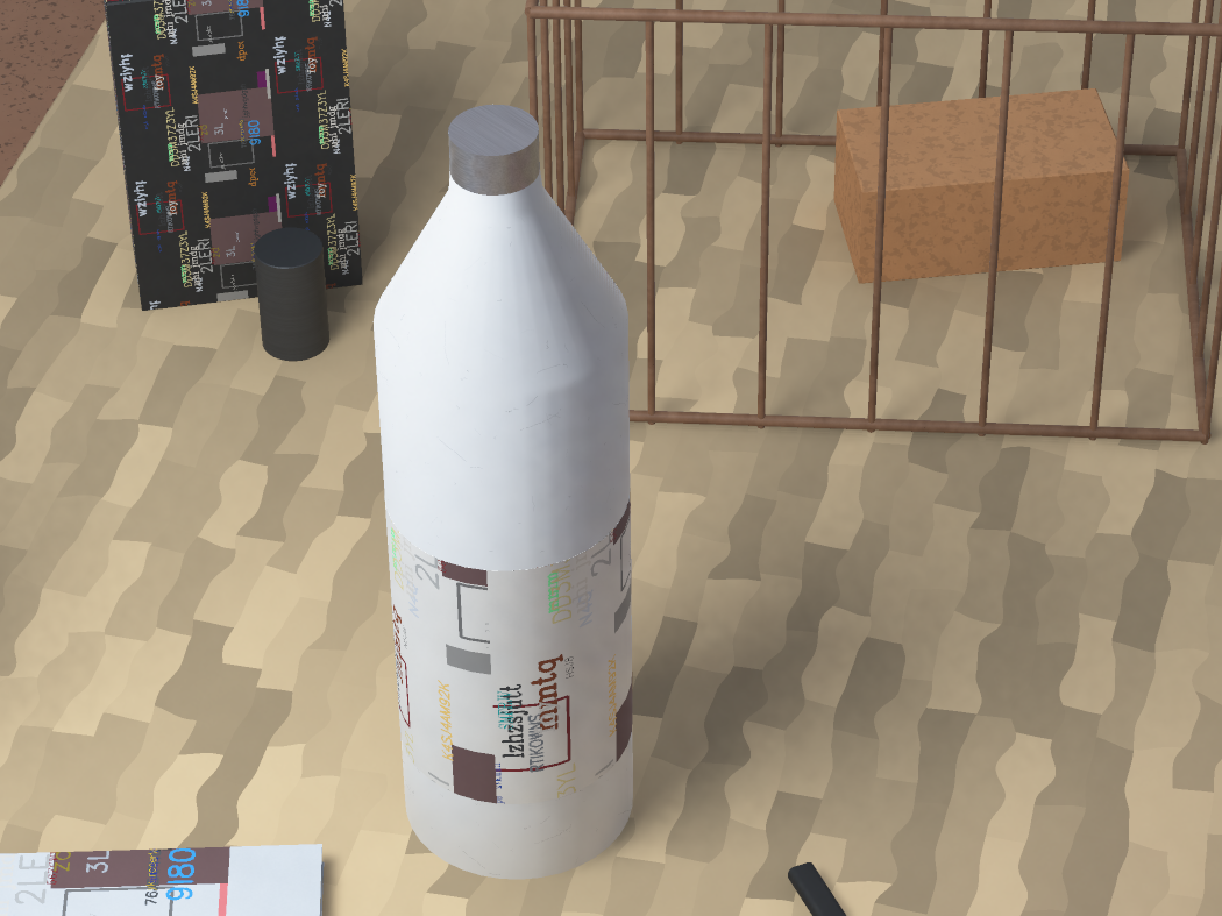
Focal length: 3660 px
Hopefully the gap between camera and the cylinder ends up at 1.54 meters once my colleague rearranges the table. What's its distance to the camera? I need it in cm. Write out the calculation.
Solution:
Real size ≈ 5.9 cm
Endpoints: (286, 228), (298, 359)
Size in the image = √((298 − 286)² + (359 − 228)²) = 132 px
Depth = focal length × real size / size in the image = 3660 × 5.9 / 132 = 163.6 cm
